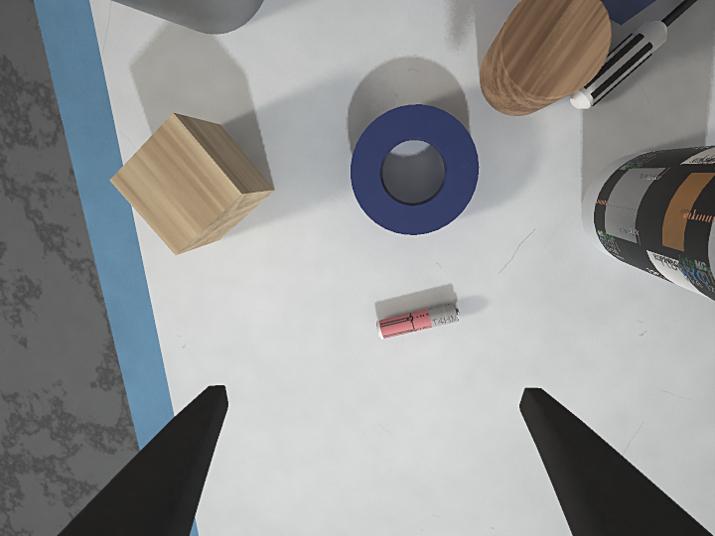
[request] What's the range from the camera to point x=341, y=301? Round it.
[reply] 23 centimetres.
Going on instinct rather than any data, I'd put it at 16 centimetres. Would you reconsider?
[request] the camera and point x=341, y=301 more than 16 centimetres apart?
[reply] Yes.
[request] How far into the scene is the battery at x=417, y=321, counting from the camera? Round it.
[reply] 22 centimetres.
